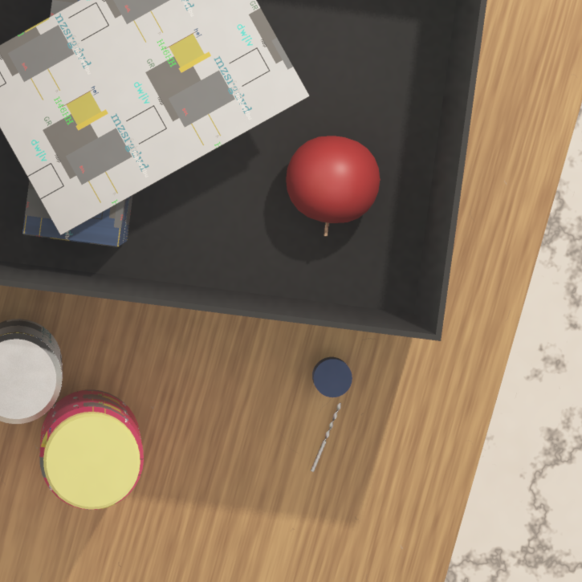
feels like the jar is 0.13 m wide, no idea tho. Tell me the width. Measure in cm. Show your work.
Distance from the camera: about 270.1 cm
Edge pixels: (40, 449), (142, 449)
Span in the image = 142 - 40 = 102 px
Focal length: about 3760 px
Actual span = distance from the camera * span in the image / focal length = 270.1 * 102 / 3760 = 7.3 cm
